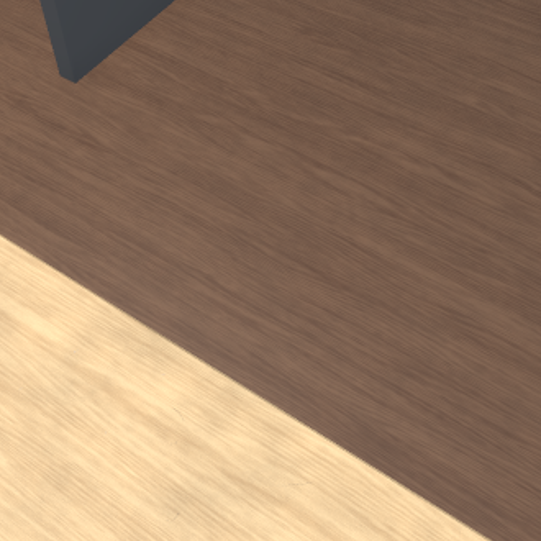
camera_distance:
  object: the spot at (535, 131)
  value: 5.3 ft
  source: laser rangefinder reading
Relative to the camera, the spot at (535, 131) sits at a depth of 5.3 ft.
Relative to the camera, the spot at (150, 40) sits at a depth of 5.9 ft.
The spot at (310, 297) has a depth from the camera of 4.5 ft.
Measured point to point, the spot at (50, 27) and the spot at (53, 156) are 0.9 ft apart.
